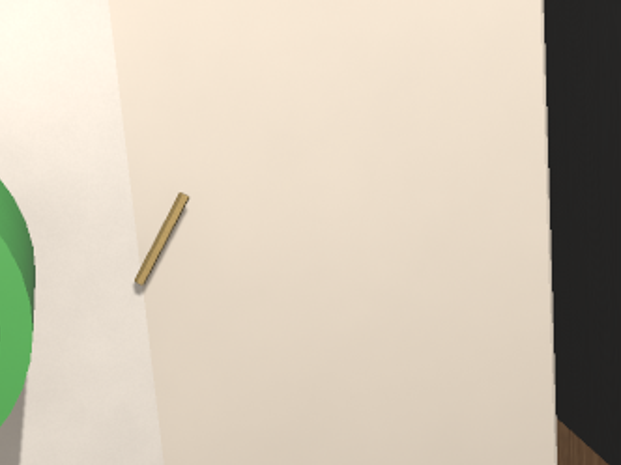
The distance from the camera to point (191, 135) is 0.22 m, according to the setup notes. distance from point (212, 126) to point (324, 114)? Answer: 0.028 m
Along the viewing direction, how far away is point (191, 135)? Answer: 0.22 m
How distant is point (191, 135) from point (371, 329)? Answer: 0.073 m
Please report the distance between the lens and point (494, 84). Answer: 0.238 m
